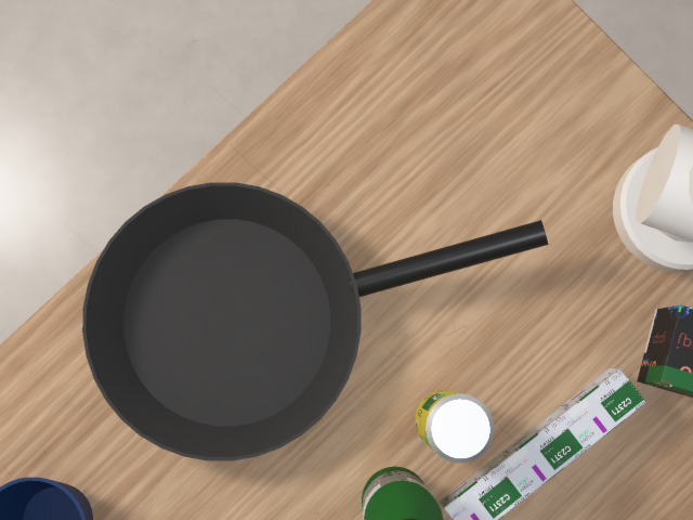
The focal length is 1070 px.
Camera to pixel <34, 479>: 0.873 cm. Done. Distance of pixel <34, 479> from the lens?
It looks closer to 0.873m, so I'd double-check that 0.873 cm.
